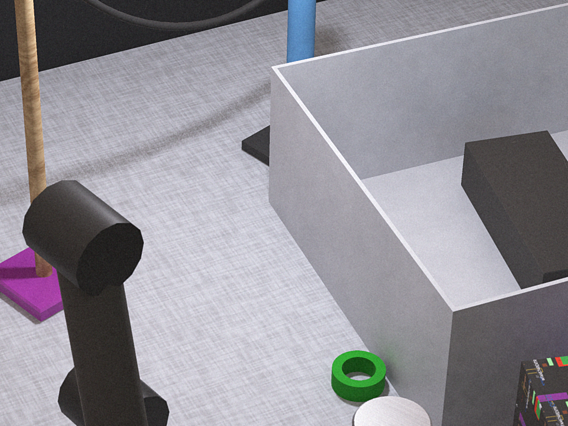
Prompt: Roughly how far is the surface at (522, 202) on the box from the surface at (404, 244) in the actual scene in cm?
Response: 27 centimetres

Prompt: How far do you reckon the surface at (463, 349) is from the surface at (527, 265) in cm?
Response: 25 centimetres

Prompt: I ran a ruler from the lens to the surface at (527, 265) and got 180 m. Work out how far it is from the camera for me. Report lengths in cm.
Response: Roughly 183 centimetres. The 180 m figure must have the wrong number or unit.

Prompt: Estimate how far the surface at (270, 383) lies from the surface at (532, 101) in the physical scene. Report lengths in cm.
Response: 49 centimetres

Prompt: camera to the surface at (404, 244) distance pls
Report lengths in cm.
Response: 165 centimetres

